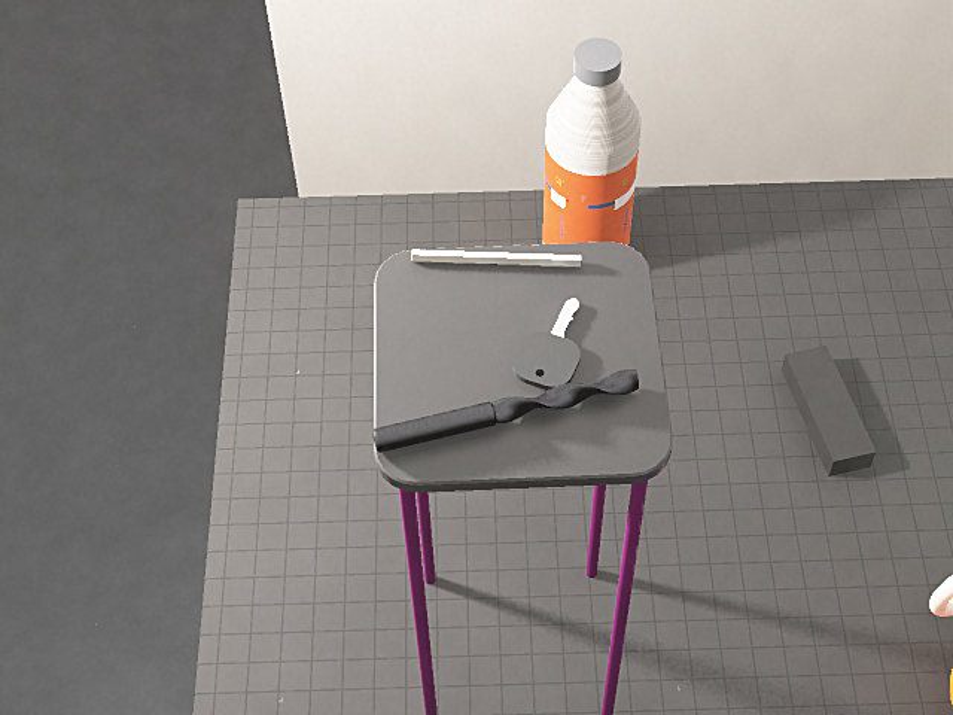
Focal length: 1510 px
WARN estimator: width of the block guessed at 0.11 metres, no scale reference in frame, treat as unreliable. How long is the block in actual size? About 0.09 metres
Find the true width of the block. About 0.033 metres
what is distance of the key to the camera About 0.66 metres
